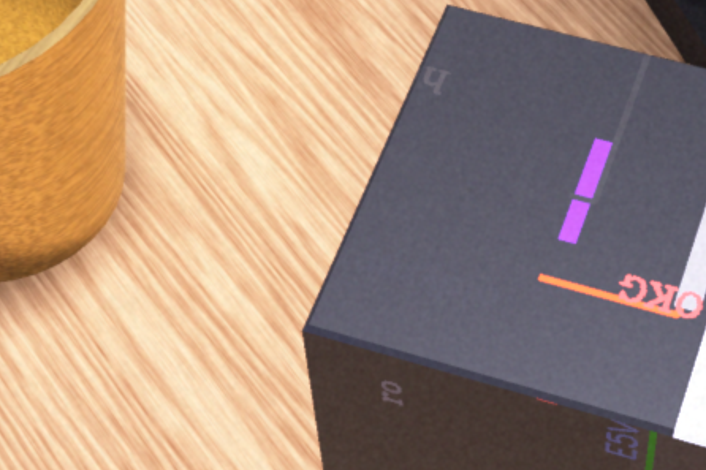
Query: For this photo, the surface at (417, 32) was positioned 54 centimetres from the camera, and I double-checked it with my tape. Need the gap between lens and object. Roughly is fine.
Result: 54 centimetres
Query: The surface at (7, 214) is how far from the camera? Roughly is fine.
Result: around 47 centimetres
